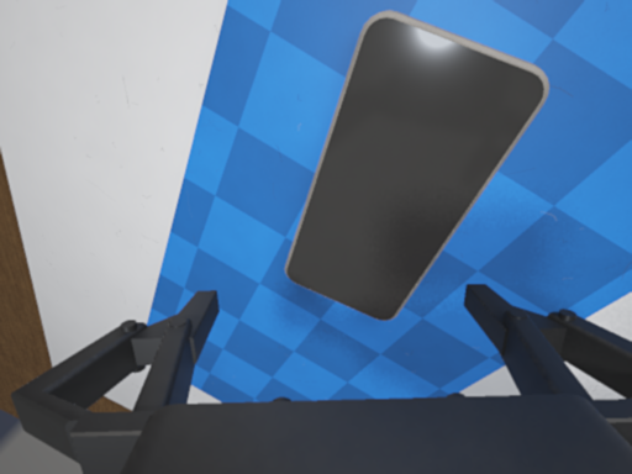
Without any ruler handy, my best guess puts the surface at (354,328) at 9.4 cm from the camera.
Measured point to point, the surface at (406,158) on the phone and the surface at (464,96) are 3.5 cm apart.
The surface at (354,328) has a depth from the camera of 25.9 cm.
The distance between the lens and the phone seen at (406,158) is 17 cm.
